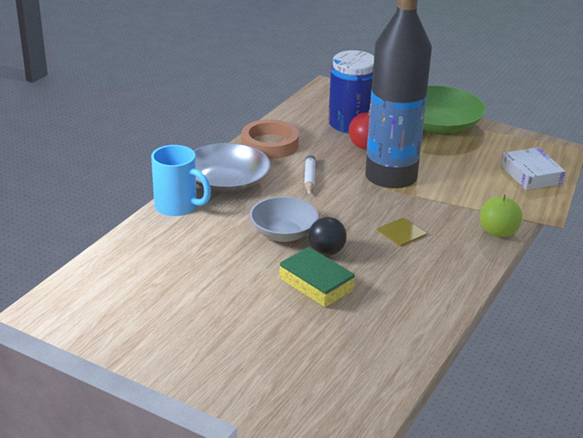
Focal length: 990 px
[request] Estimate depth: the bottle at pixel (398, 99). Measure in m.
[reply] 1.53 metres
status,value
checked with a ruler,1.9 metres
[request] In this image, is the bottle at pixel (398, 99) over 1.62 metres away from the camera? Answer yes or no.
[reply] Yes
